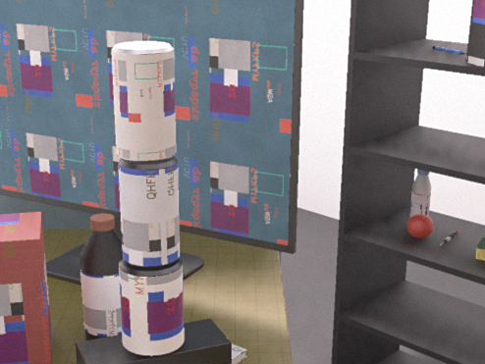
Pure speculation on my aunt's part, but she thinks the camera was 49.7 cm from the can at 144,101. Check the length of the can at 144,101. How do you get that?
Depth ≈ 87.2 cm
Endpoints: (142, 41), (145, 163)
Apparent span = sqrt((145 - 142)^2 + (163 - 41)^2) = 122 px
Focal length ≈ 820 px
Physical span = depth * apparent span / focal length = 87.2 * 122 / 820 = 13.0 cm
